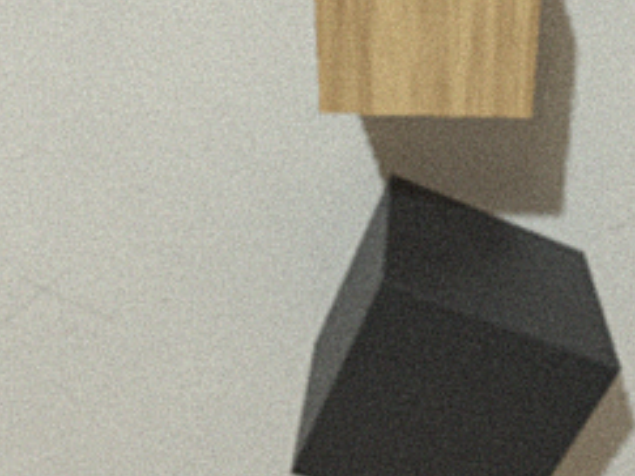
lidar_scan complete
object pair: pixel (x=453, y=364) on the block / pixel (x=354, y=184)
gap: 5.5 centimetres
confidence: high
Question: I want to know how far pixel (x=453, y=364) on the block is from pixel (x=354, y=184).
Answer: 5.5 centimetres

